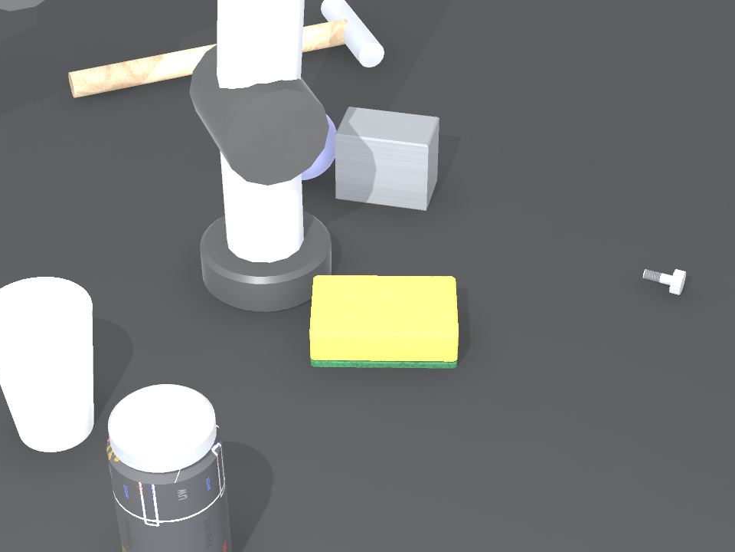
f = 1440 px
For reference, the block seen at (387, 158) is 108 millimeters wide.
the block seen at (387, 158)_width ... 108 millimeters
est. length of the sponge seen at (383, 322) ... 136 millimeters
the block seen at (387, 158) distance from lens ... 1511 millimeters
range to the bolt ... 1414 millimeters
